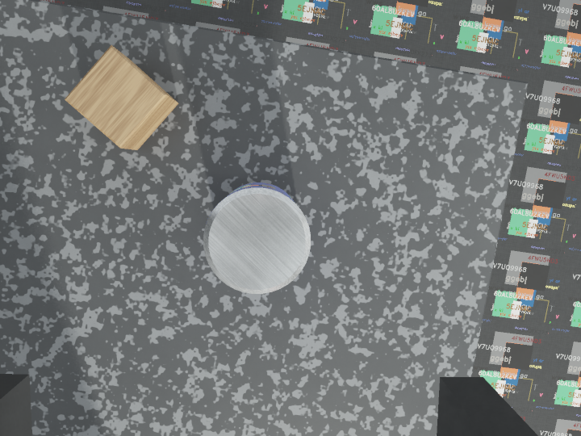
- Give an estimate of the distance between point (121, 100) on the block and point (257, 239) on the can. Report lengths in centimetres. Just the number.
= 15.3
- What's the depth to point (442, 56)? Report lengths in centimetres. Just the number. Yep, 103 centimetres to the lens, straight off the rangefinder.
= 103
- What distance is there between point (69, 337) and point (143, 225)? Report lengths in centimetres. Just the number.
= 12.3
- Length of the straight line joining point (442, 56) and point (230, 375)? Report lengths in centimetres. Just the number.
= 84
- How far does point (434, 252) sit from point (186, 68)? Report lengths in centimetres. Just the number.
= 27.6
